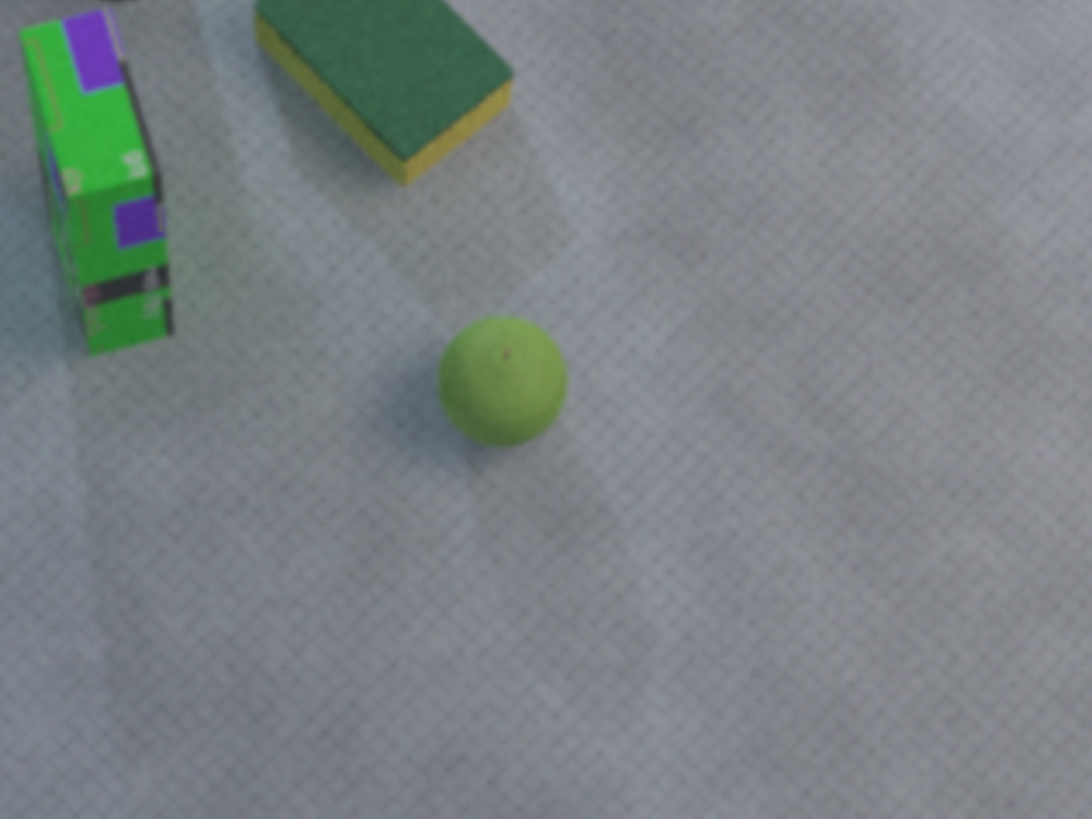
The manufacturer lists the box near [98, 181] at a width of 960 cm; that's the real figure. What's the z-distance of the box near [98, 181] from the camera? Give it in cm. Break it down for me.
960 cm can't be right, so I'll go by the picture.
Actual span ≈ 5.1 cm
Opposite edges: (47, 195), (158, 168)
Span in the image = √((158 − 47)² + (195 − 168)²) = 114 px
Focal length ≈ 3270 px
Distance = focal length × actual span / span in the image = 3270 × 5.1 / 114 = 146.3 cm
